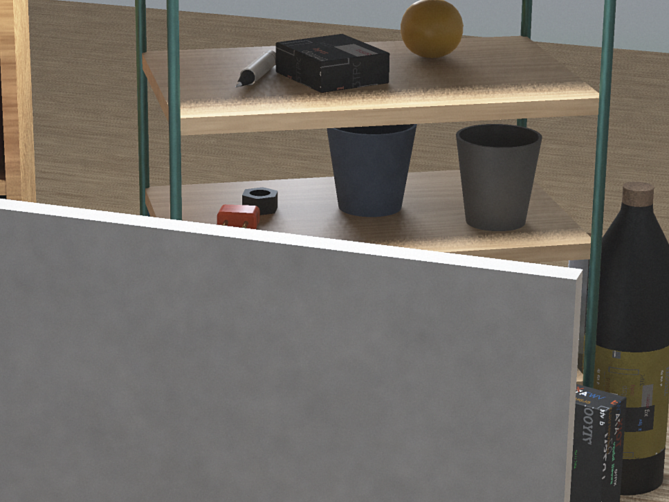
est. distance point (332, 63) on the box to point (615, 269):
1.2 ft
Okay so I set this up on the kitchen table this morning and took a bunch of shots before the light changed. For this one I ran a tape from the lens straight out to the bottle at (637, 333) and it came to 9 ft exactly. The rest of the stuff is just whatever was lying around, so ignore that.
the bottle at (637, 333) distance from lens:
9 ft
